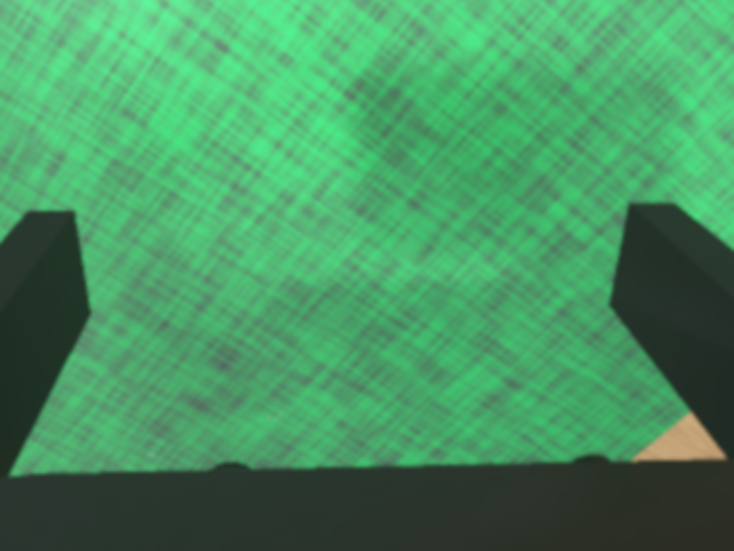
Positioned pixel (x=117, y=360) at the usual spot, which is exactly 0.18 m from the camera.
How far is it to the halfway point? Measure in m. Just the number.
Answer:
0.09
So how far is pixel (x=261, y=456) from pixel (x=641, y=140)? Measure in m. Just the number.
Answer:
0.137
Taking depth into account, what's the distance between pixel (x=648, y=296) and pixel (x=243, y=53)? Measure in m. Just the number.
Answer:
0.096
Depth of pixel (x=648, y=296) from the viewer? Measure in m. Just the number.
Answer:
0.13
